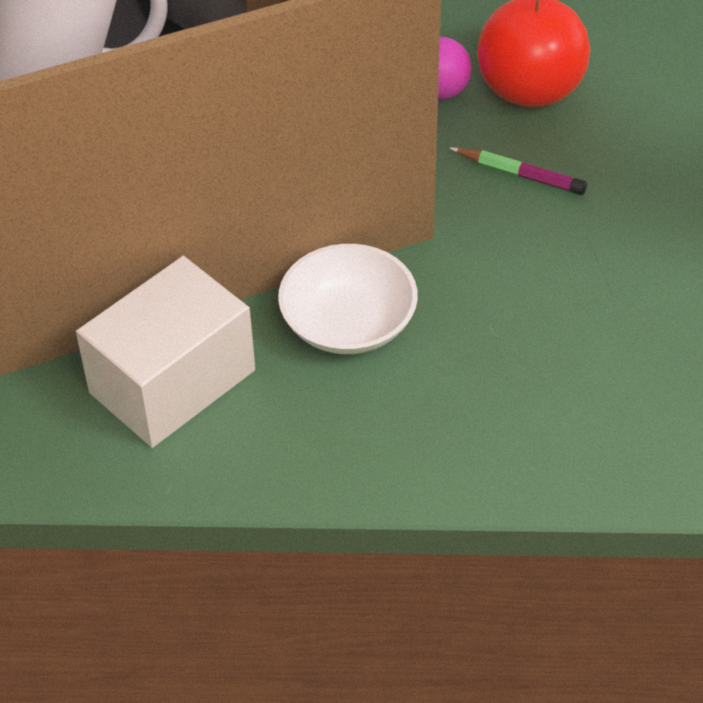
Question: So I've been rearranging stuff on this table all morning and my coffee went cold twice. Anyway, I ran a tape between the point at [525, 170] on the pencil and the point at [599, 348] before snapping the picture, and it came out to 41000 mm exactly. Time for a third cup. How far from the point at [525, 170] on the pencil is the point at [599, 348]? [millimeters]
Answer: That 41000 mm doesn't fit this picture. I'd estimate 152 mm.

